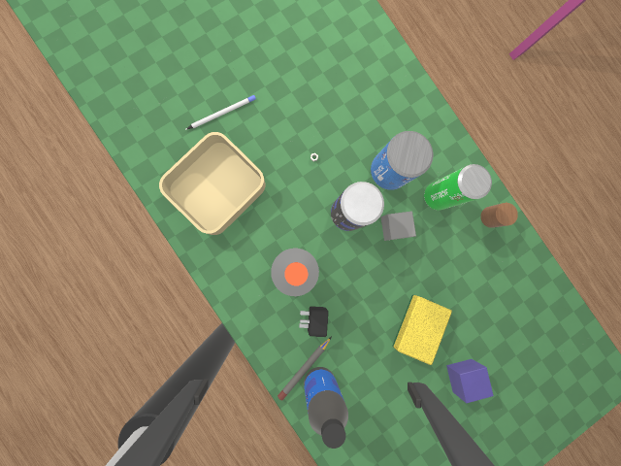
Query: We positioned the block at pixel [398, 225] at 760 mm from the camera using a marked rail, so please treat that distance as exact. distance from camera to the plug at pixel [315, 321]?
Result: 732 mm
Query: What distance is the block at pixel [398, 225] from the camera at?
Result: 760 mm
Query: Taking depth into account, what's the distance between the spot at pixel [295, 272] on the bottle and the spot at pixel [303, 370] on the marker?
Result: 313 mm
